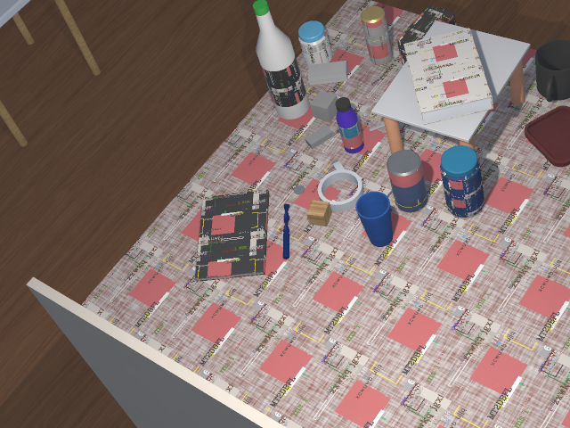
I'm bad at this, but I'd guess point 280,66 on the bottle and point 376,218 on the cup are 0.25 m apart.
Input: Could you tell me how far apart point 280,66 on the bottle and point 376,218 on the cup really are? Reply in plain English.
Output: Roughly 0.43 m.
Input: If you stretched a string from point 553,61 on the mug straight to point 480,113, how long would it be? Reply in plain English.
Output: Just about 0.3 m.
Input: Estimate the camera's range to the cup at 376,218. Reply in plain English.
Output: It's 1.88 m away.
